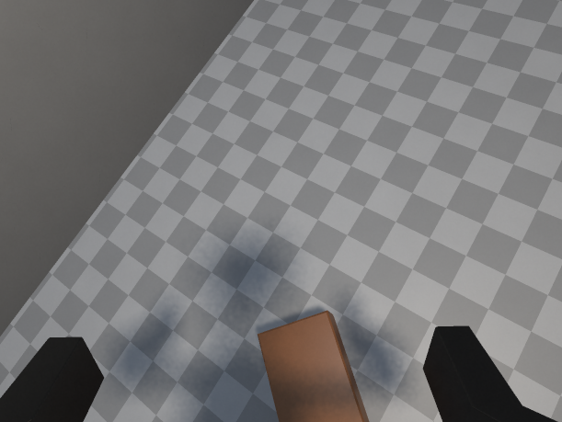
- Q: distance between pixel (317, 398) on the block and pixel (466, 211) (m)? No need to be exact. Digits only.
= 0.17
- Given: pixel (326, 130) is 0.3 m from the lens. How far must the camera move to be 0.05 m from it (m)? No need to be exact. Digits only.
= 0.25
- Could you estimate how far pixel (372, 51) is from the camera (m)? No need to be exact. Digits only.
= 0.32
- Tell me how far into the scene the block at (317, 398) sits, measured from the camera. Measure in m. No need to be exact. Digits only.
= 0.19
